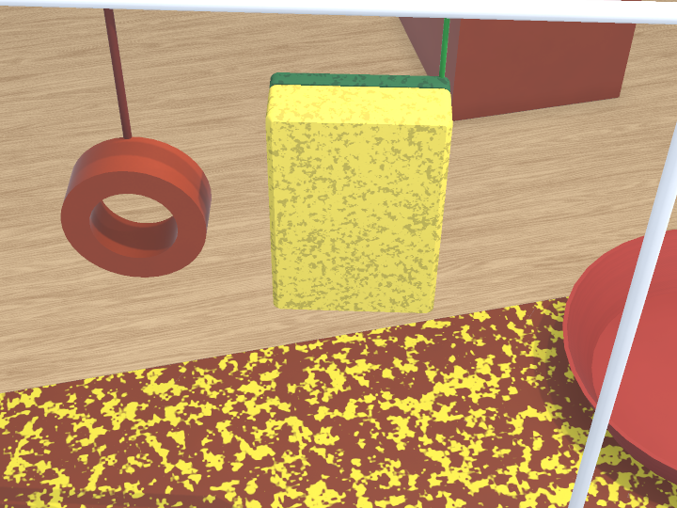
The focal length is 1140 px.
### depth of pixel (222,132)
237.4 centimeters

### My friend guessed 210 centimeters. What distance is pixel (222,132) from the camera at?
237.4 centimeters

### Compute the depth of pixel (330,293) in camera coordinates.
42.4 centimeters

